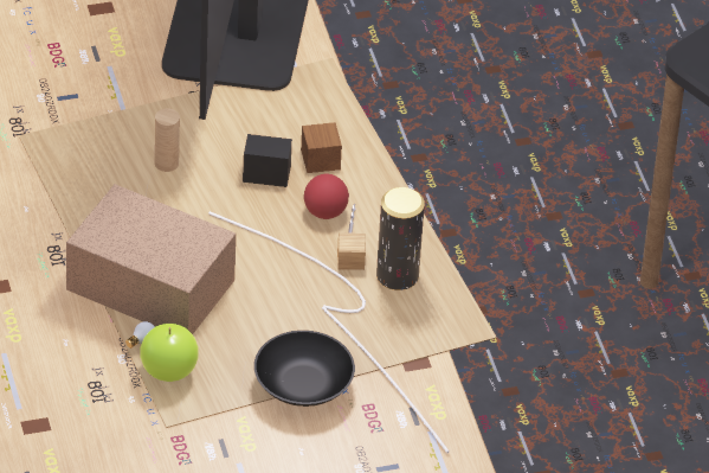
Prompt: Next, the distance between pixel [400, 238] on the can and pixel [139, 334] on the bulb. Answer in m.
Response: 0.34 meters

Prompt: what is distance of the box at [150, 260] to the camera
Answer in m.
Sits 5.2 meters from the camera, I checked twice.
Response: 5.2 meters

